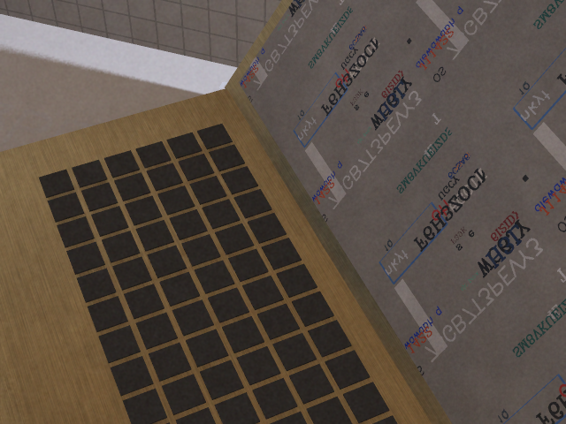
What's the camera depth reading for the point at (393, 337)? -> 42.7 centimeters
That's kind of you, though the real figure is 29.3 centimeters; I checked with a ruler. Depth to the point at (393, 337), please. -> 29.3 centimeters
